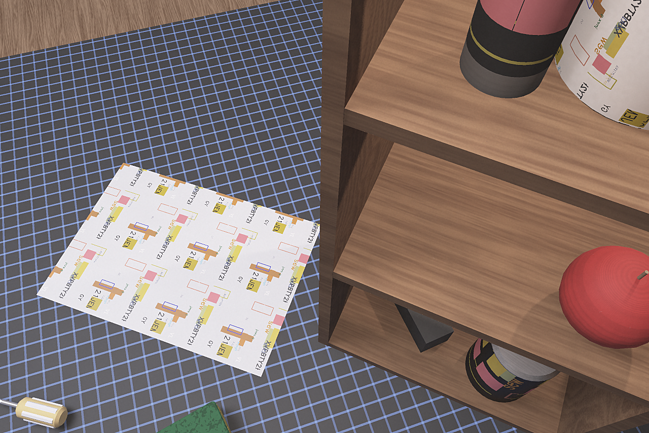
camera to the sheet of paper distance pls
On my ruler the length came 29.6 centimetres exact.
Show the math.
Physical size: about 29.6 cm (as stated)
Opposite edges: (82, 224), (291, 301)
Apparent size = sqrt((291 - 82)^2 + (301 - 224)^2) = 223 px
Focal length: about 540 px
Depth = focal length * physical size / apparent size = 540 * 29.6 / 223 = 71.7 cm
